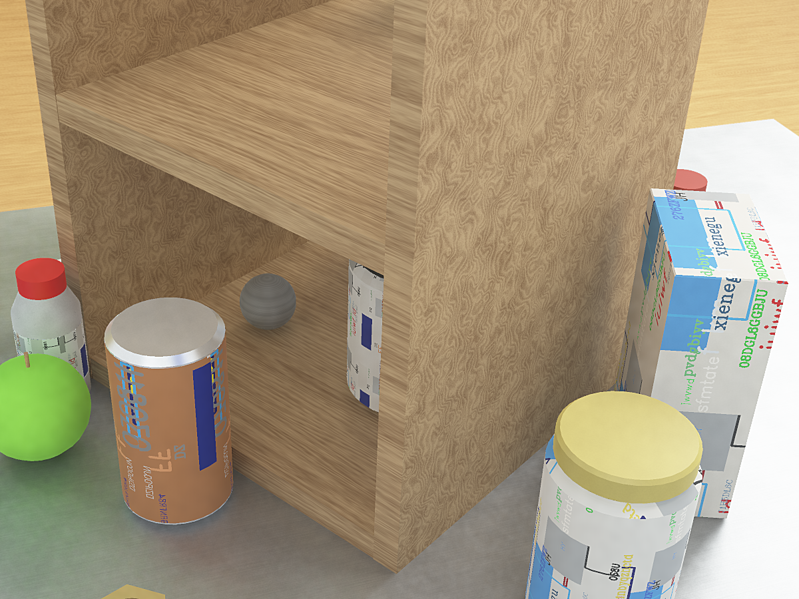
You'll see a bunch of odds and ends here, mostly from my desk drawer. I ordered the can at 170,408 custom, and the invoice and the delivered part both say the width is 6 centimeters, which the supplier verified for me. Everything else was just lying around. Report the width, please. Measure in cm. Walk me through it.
Real size = 6.0 cm (your figure)
No estimate is needed, so the answer is 6.0 cm.
